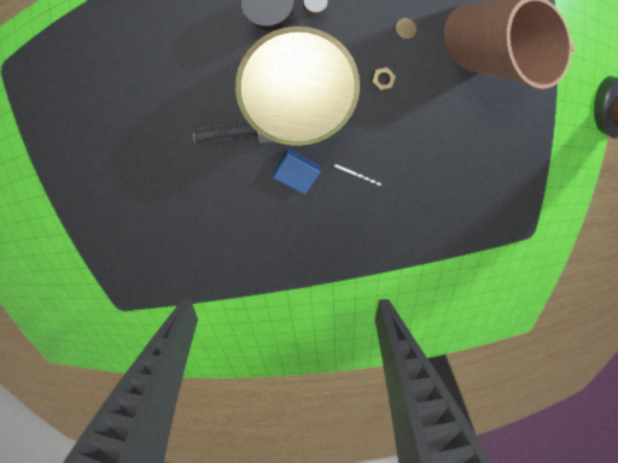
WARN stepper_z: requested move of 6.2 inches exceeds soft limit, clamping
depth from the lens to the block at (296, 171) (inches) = 11.4
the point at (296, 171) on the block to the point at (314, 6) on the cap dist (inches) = 6
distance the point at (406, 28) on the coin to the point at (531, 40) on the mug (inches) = 4.7
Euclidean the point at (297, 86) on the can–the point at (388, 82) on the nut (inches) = 5.3
